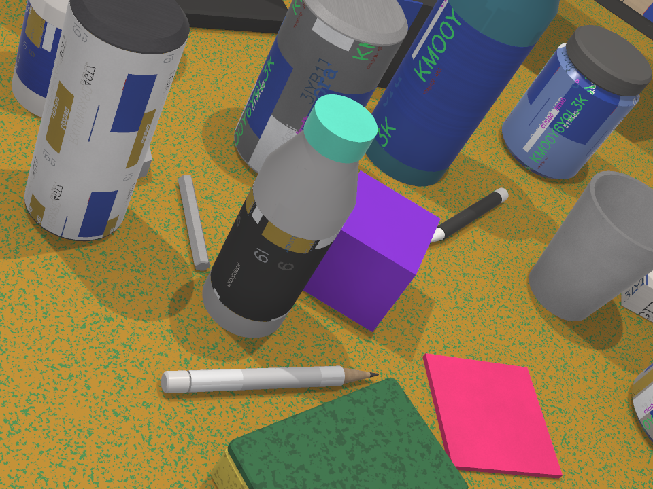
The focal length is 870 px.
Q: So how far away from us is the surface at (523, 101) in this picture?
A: approximately 661 mm
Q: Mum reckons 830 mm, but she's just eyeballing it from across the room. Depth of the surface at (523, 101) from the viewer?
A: approximately 661 mm
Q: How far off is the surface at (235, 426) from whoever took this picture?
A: approximately 417 mm
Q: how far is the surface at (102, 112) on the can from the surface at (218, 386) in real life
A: approximately 141 mm
